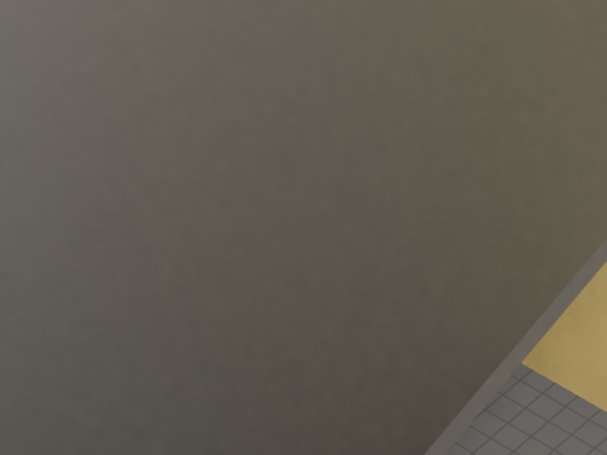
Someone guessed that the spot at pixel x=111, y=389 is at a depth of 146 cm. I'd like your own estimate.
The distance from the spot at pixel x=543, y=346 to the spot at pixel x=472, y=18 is 45 cm.
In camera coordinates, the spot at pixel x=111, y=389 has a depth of 111 cm.
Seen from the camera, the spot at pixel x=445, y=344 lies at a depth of 129 cm.
